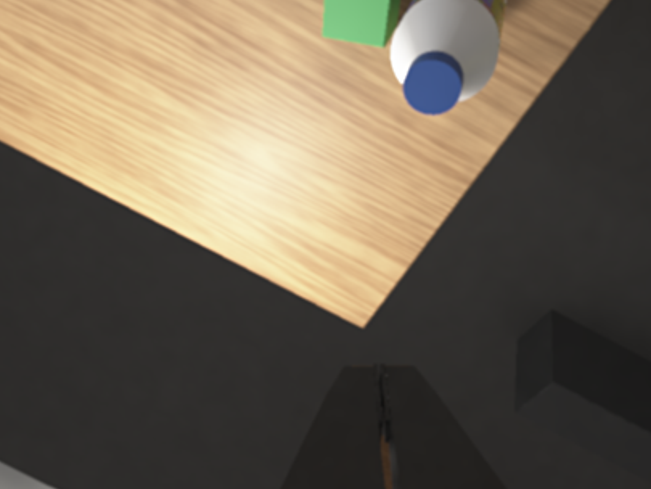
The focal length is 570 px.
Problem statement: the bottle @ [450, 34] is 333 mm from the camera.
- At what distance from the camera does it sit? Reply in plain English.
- 333 mm from the camera.
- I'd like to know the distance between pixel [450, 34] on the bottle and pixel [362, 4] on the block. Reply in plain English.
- I get 121 mm.
